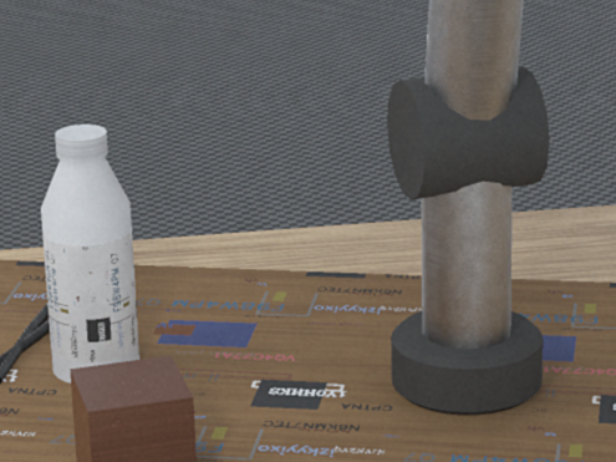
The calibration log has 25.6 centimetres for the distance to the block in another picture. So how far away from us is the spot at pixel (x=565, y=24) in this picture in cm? 527.9
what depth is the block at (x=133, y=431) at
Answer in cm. 114.4
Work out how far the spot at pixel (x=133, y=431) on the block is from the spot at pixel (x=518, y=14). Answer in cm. 30.5
